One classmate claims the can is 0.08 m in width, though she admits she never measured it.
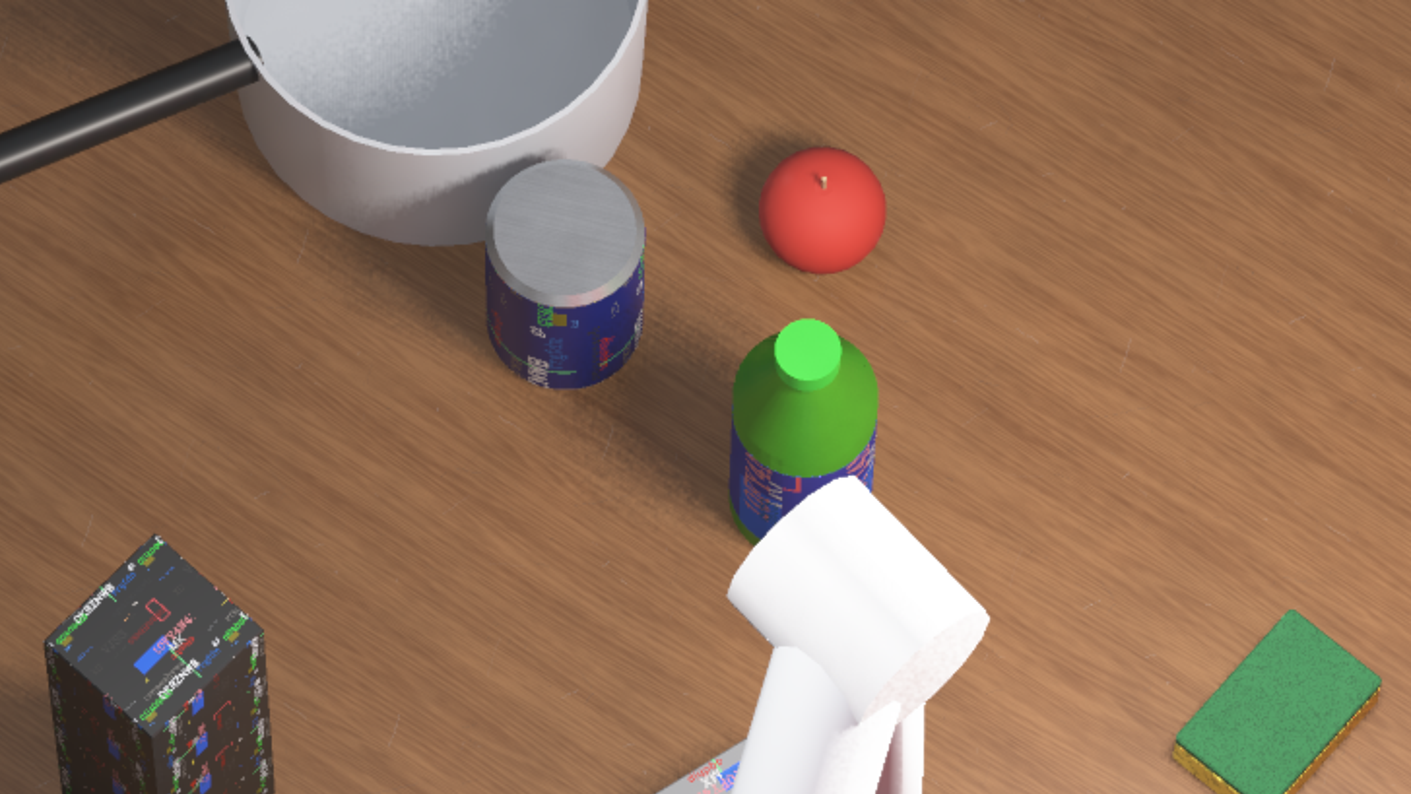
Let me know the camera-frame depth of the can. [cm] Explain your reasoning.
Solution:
Actual size ≈ 7.2 cm
Edges: (486, 274), (643, 274)
Apparent size = 643 - 486 = 157 px
Focal length ≈ 11000 px
Depth = focal length · actual size / apparent size = 11000 · 7.2 / 157 = 504.5 cm
